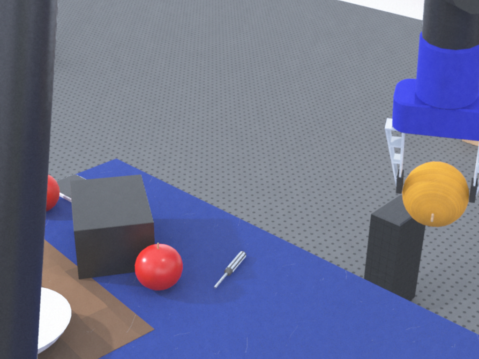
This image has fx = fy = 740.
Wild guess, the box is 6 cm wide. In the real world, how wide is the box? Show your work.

Distance: about 115.1 cm
Edges: (73, 230), (153, 222)
Span in the image = sqrt((153 - 73)^2 + (230 - 222)^2) = 80 px
Physical span = distance * span in the image / focal length = 115.1 * 80 / 740 = 12.4 cm
